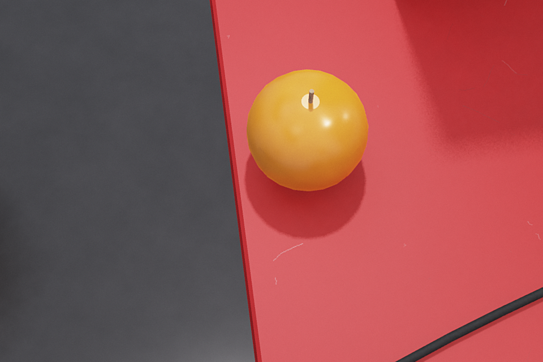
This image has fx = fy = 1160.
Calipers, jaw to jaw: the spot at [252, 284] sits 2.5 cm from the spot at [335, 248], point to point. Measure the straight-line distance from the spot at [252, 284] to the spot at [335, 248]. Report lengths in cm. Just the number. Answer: 2.5
